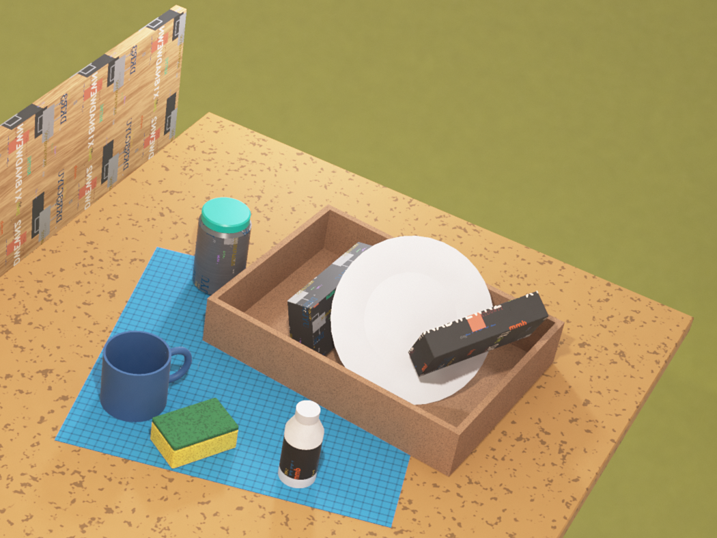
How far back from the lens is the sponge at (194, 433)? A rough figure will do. 2.1 meters
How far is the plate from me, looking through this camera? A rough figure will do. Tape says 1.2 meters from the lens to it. 1.2 meters
